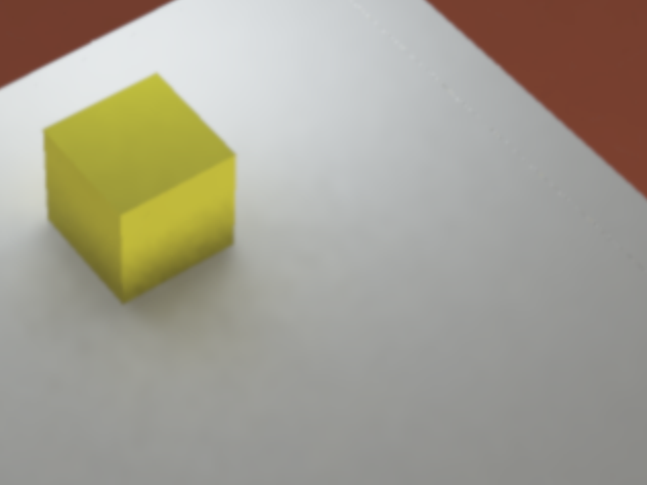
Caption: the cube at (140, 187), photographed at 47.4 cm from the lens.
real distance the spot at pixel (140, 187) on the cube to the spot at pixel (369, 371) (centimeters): 5.5
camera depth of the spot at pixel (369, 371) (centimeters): 48.2
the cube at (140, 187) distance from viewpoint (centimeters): 47.4
